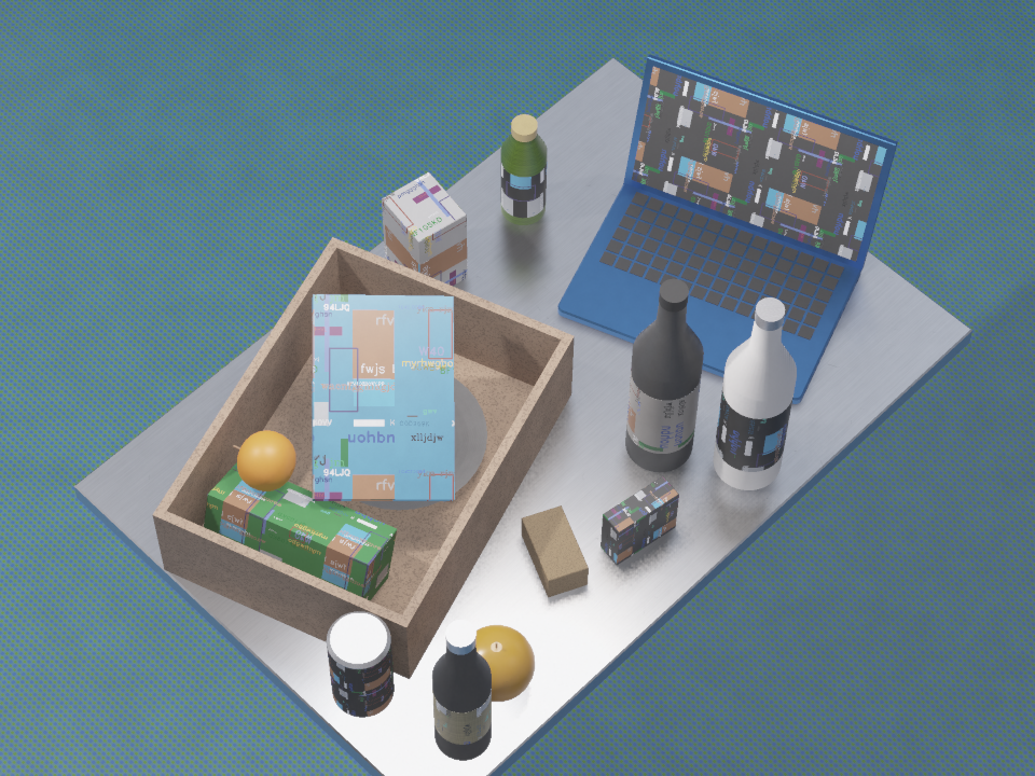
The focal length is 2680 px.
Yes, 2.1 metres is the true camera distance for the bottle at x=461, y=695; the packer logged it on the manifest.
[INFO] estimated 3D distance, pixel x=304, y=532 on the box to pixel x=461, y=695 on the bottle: 0.2 metres.
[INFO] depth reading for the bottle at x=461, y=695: 2.1 metres.
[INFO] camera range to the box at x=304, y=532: 2.2 metres.
